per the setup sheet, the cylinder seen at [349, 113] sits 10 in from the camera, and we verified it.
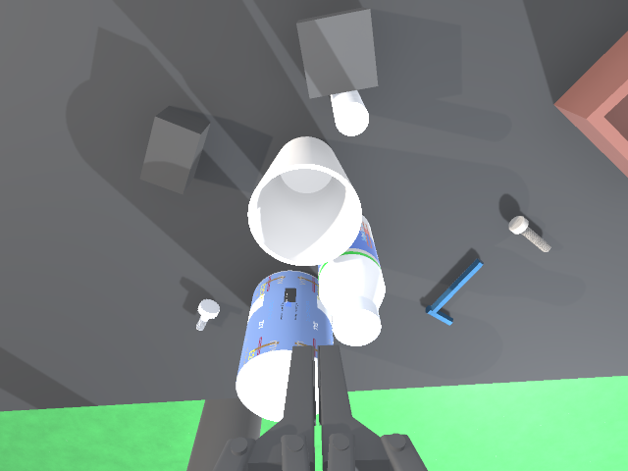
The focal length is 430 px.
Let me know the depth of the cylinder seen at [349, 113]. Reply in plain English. The answer is 10 in.
